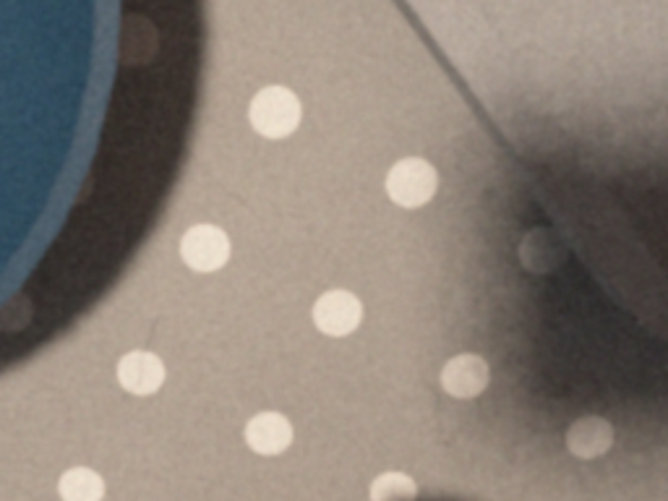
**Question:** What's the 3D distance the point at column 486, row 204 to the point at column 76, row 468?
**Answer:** Approx. 3.2 inches

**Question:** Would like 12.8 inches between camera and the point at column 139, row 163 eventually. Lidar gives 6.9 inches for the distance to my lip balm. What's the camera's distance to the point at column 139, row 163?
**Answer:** Approx. 6.2 inches

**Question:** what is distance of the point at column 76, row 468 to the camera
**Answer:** Approx. 6.7 inches

